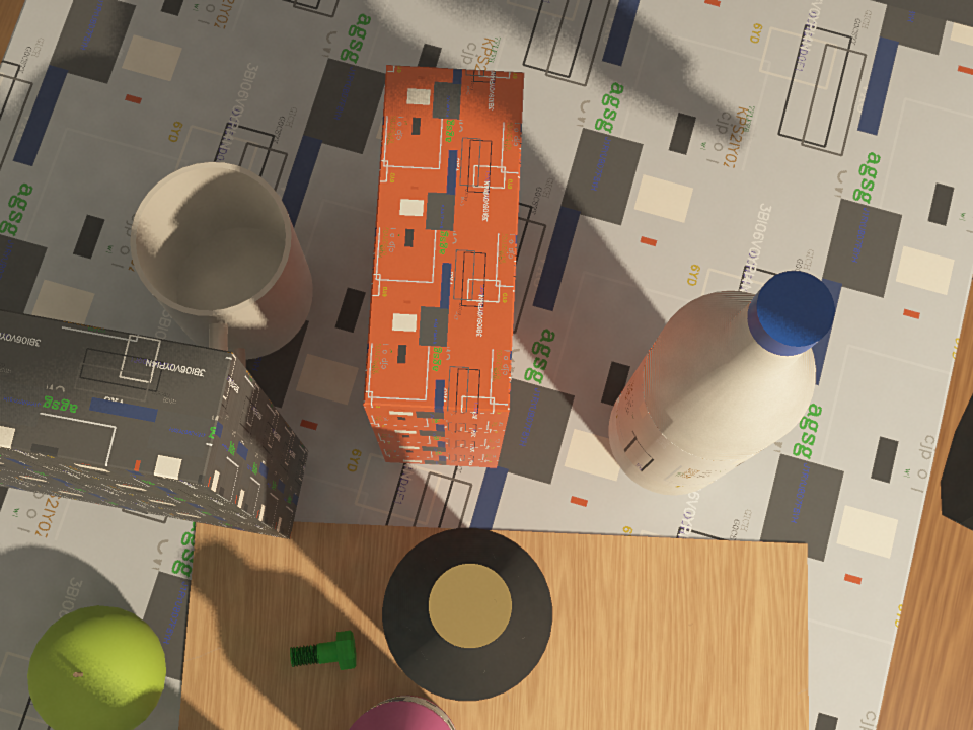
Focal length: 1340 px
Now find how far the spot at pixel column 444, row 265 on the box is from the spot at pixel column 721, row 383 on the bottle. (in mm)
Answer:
138
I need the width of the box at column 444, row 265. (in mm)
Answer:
66
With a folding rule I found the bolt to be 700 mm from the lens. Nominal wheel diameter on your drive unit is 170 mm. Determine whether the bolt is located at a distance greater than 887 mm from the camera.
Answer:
Nope.
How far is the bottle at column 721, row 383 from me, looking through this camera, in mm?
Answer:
536
